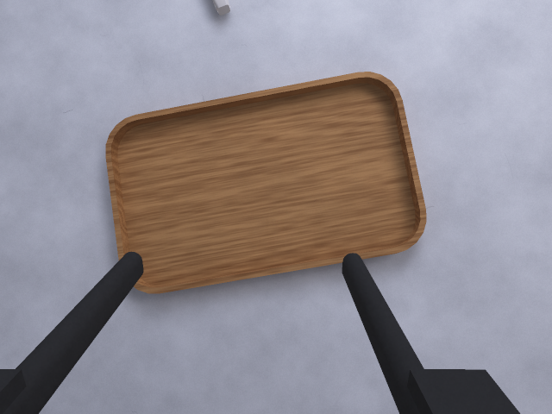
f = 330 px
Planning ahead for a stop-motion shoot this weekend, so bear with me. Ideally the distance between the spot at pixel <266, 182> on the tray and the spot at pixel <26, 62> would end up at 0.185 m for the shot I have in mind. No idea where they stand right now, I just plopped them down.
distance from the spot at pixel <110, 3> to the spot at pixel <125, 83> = 0.074 m
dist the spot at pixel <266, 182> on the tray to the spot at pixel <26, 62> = 0.236 m
